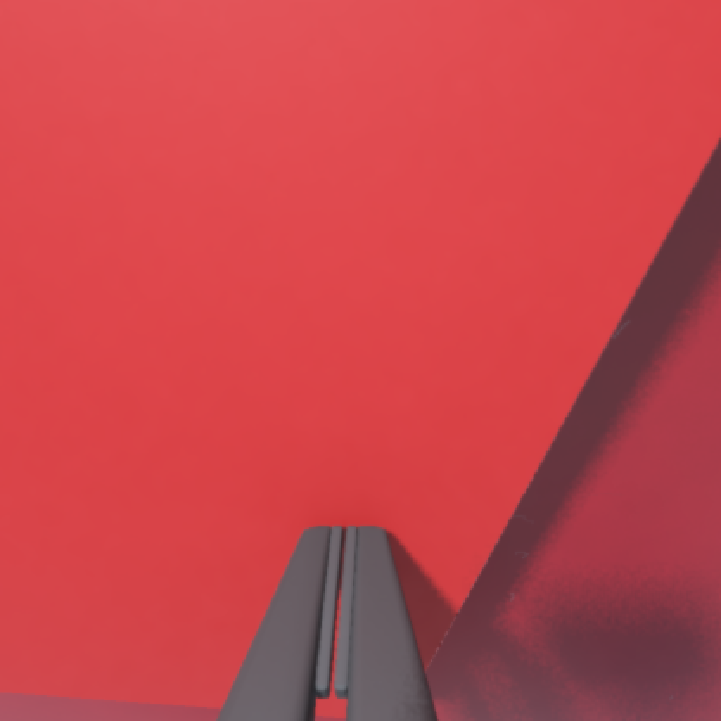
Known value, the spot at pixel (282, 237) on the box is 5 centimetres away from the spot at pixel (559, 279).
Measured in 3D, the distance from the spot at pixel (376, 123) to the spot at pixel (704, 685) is 32 centimetres.
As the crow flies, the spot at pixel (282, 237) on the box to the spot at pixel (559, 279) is 5 centimetres.
